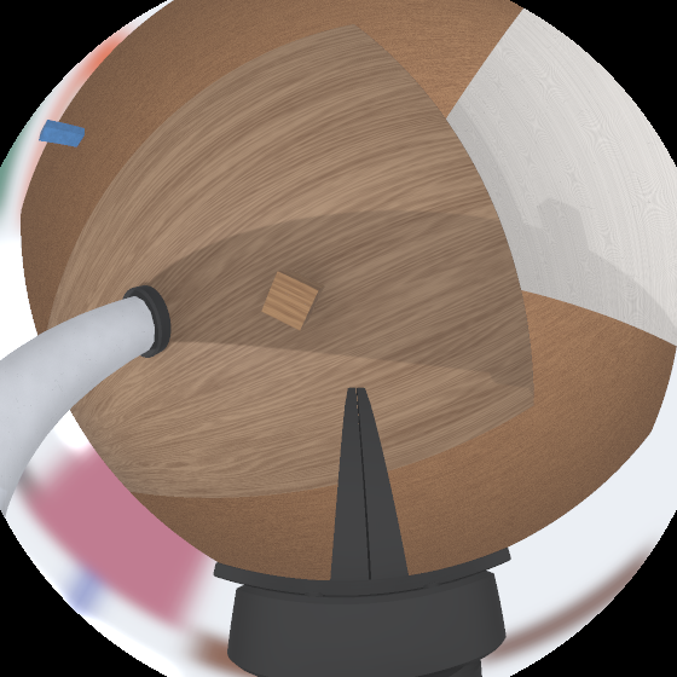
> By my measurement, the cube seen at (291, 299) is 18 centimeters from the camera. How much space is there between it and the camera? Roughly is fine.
18 centimeters
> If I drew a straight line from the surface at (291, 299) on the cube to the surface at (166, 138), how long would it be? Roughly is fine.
28 centimeters
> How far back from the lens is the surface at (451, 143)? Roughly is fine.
15 centimeters
